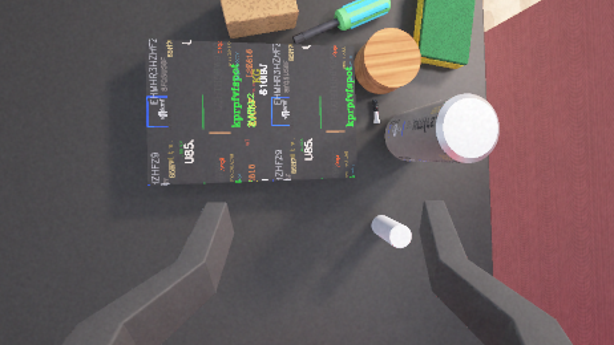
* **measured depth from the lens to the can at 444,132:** 271 mm
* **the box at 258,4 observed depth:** 340 mm
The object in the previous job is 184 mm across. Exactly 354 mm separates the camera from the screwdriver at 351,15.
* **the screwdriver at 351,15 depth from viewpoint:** 354 mm
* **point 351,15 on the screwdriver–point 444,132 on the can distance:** 164 mm
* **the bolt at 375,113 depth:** 375 mm
